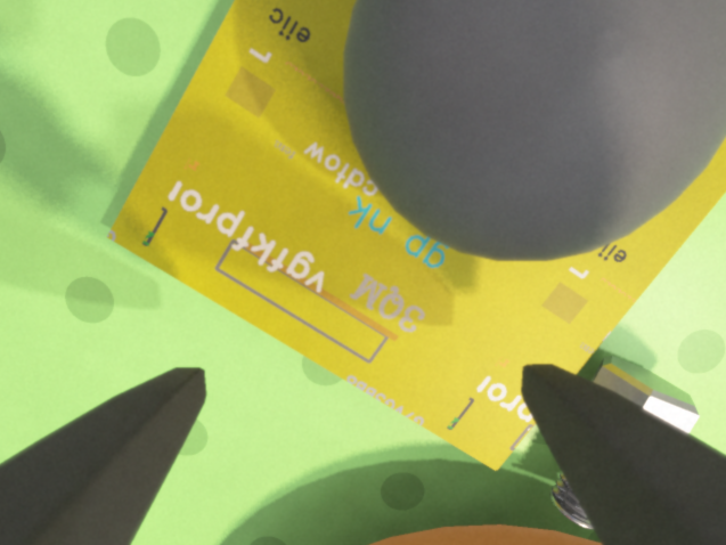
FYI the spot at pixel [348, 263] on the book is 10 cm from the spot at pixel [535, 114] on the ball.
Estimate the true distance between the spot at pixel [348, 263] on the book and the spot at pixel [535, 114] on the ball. 10 cm.
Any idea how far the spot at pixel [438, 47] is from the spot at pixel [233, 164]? 9.8 cm.
